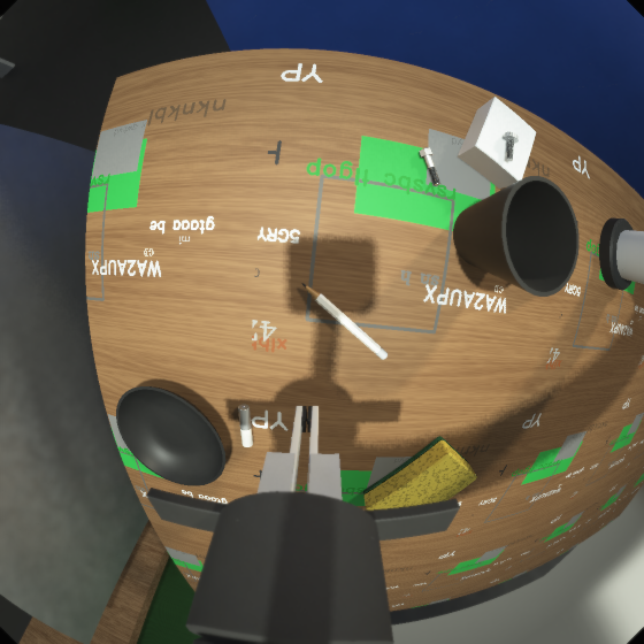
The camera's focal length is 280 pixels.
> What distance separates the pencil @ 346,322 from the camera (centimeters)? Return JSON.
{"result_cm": 21}
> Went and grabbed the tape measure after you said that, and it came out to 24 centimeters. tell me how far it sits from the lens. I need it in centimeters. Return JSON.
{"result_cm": 24}
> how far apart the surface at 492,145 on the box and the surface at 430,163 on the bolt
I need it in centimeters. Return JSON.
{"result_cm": 6}
